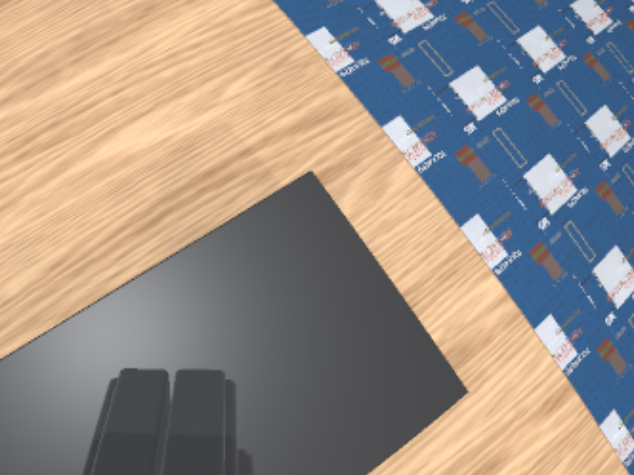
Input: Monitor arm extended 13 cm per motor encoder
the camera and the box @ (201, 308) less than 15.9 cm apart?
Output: No
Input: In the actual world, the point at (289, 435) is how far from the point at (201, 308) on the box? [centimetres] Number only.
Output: 5.4
